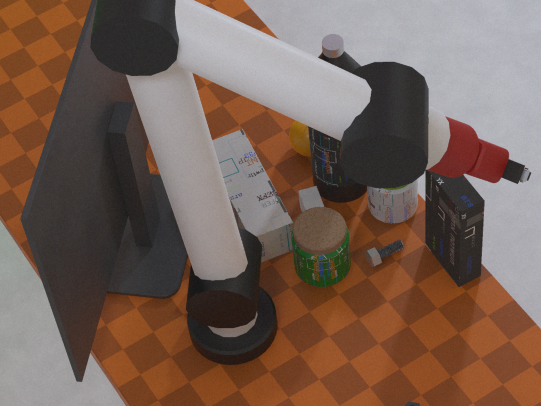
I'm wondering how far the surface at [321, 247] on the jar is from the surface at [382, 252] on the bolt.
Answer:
Straight line: 0.12 m.
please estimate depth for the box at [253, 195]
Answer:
It's roughly 2.34 m from the lens.
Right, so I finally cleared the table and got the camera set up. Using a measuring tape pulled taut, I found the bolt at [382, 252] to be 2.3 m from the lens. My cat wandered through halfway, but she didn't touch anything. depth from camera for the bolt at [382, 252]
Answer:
Depth: 2.3 m.
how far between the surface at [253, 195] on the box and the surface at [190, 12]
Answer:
I get 0.63 m.
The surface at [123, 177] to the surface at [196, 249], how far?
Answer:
I get 0.22 m.
